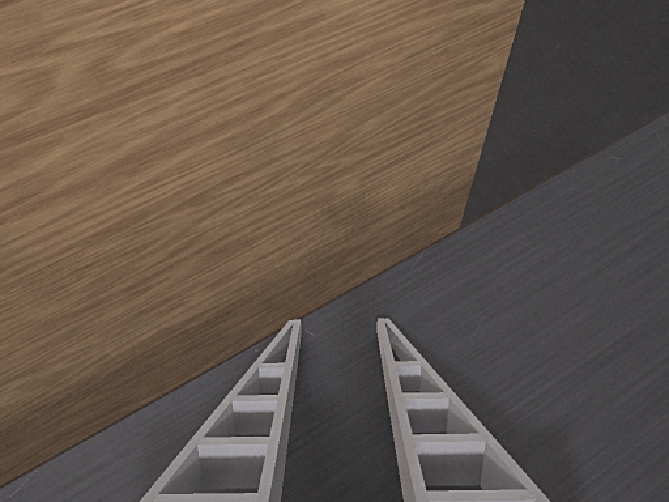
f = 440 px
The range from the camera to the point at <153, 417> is 148 mm.
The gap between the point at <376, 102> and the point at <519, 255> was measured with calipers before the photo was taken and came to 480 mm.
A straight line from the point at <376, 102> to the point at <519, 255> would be 480 mm long.
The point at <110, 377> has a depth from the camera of 762 mm.
